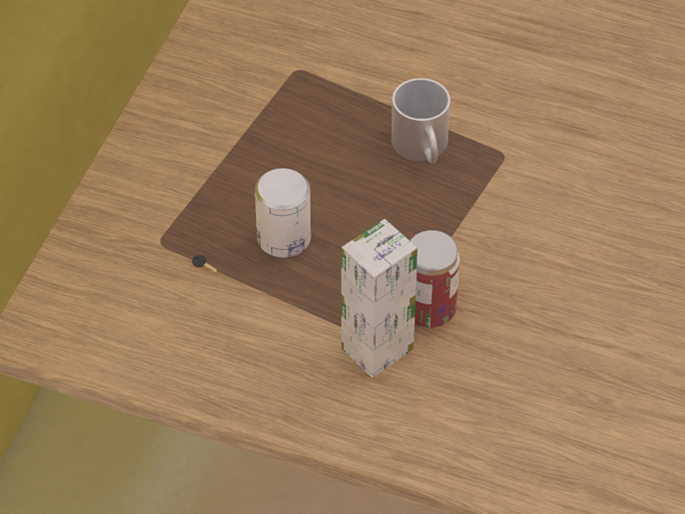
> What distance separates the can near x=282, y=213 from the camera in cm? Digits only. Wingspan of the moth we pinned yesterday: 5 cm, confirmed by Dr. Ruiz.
295
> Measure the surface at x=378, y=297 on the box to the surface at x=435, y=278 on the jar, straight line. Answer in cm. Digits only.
12
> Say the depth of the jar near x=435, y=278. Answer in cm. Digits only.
287
